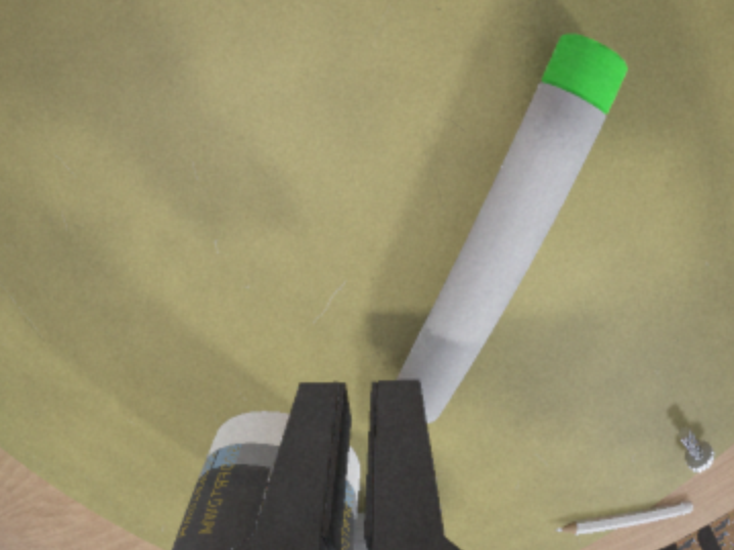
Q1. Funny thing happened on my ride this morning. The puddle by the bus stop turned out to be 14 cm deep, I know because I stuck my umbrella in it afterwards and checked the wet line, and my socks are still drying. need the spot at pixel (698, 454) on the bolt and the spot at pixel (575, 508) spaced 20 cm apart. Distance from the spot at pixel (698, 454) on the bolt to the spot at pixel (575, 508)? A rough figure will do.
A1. 6 cm

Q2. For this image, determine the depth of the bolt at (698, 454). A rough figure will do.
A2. 13 cm

